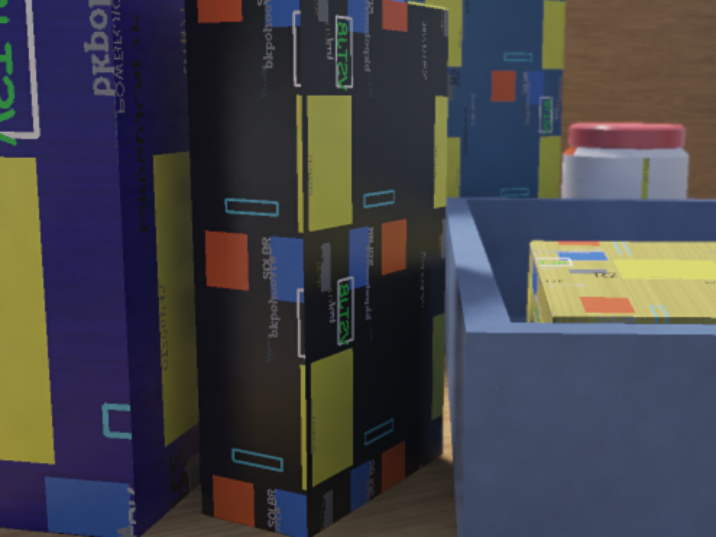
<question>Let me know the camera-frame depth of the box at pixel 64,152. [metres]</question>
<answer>Around 0.31 m</answer>
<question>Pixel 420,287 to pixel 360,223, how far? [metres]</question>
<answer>Around 0.048 m</answer>
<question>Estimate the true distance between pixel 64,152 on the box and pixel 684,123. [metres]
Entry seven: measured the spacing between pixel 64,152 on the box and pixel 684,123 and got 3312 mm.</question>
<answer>3.312 m</answer>
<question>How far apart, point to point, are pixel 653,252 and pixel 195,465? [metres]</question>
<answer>Around 0.176 m</answer>
